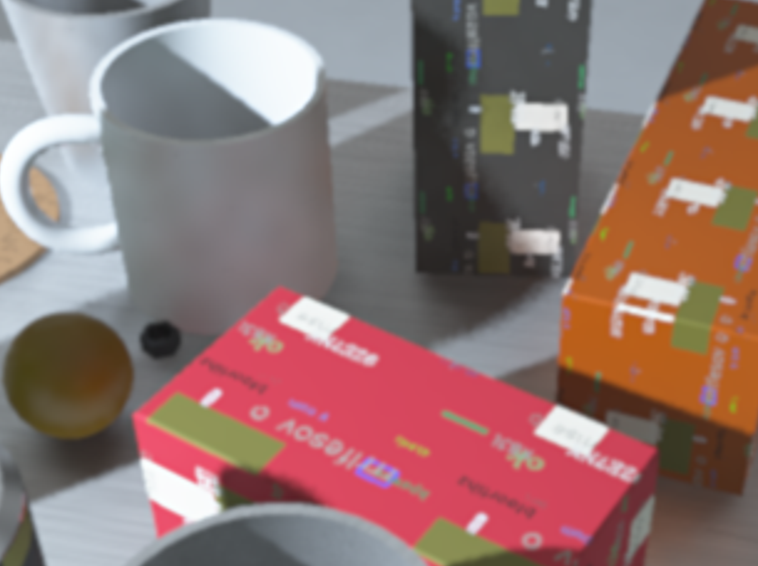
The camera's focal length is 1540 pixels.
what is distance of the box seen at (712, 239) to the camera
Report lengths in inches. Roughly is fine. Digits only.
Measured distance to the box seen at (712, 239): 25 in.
25
